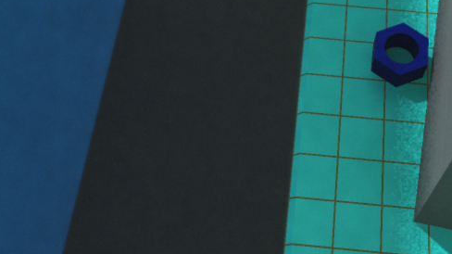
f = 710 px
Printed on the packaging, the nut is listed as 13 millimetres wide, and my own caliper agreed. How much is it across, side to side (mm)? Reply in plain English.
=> The span of the nut from edge to edge is 13 mm.
